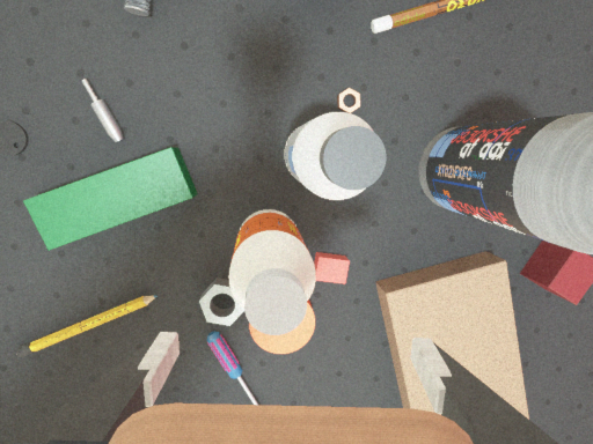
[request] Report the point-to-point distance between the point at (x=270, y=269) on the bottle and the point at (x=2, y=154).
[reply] ~24 centimetres
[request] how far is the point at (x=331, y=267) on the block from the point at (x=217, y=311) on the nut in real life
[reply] ~10.1 centimetres
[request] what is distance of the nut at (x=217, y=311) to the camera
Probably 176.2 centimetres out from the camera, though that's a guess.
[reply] ~32.4 centimetres
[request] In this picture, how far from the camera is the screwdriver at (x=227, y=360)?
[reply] ~32.9 centimetres
